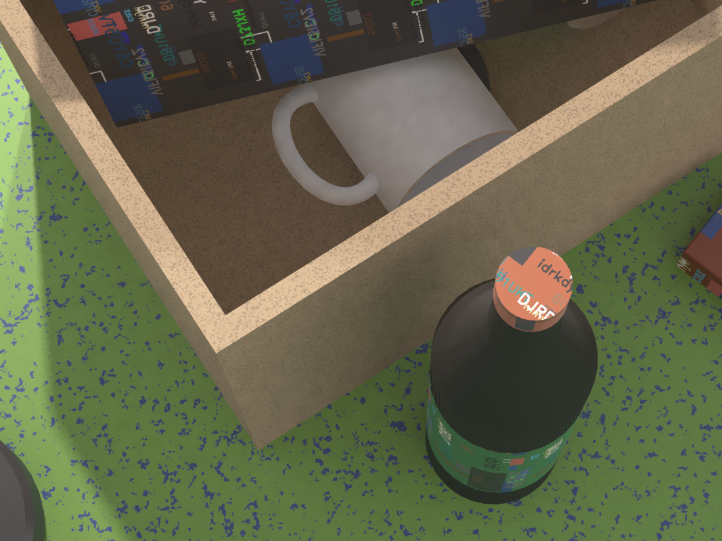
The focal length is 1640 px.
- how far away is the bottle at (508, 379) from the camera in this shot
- About 703 mm.
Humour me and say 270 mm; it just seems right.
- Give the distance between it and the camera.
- About 703 mm.
